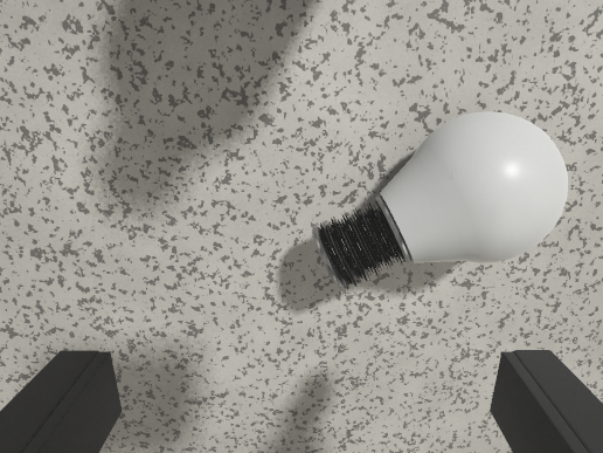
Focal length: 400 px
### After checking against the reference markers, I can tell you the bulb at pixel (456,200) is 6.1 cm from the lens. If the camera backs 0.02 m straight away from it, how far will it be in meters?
That comes to 0.081 m.

